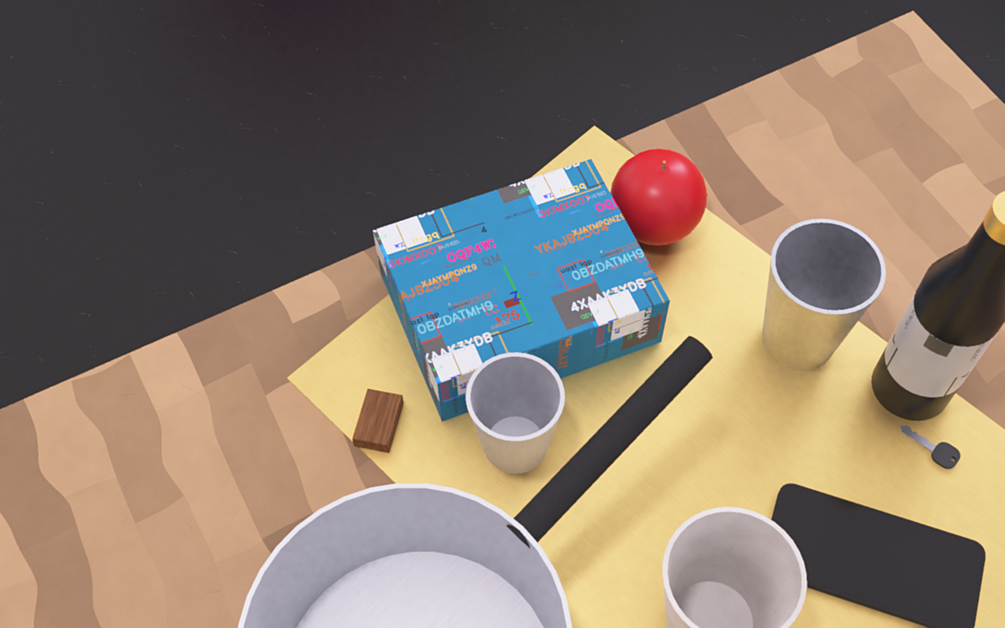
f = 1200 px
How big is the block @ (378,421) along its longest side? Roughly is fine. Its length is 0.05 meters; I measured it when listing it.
Using the given value, 0.05 meters.

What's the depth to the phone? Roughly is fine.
0.92 meters.

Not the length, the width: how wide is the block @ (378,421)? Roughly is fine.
0.03 meters

